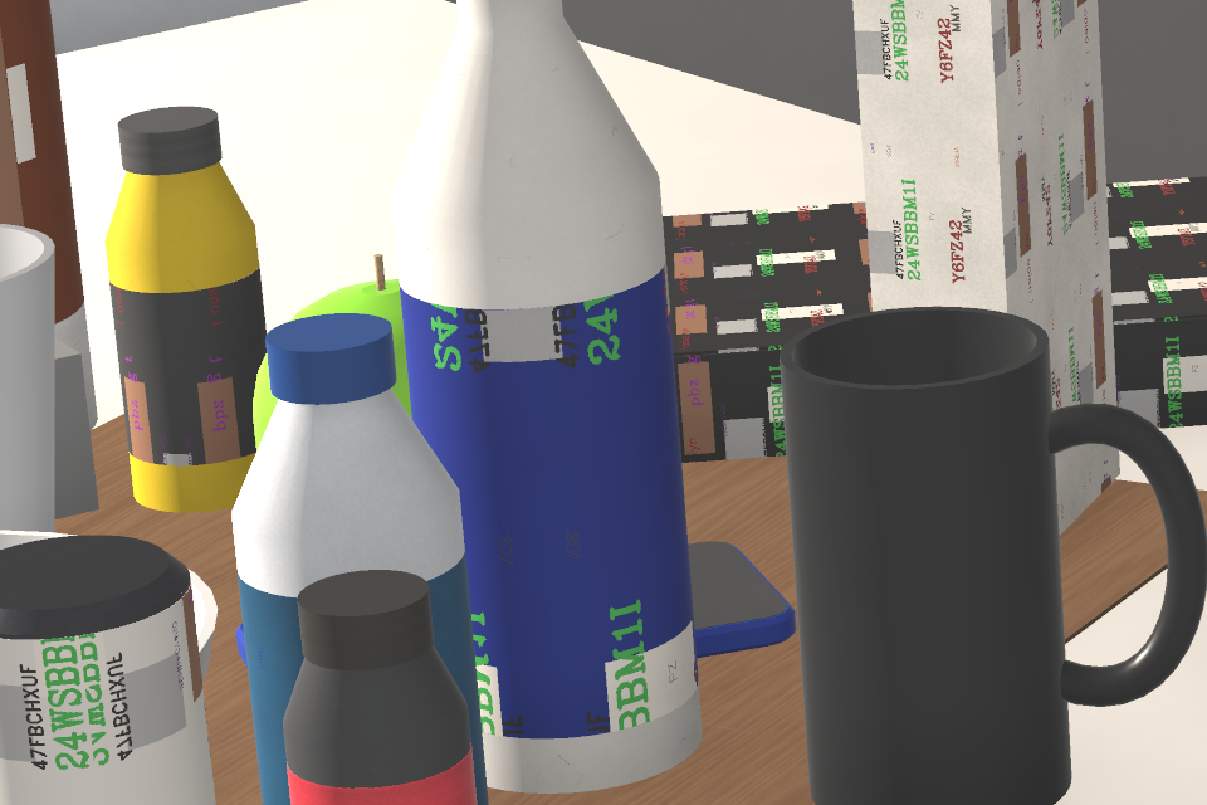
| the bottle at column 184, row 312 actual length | 12.2 centimetres |
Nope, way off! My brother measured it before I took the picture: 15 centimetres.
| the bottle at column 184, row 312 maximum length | 15 centimetres |
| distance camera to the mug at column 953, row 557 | 142.8 centimetres |
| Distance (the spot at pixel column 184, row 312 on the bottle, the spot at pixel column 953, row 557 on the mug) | 43.4 centimetres |
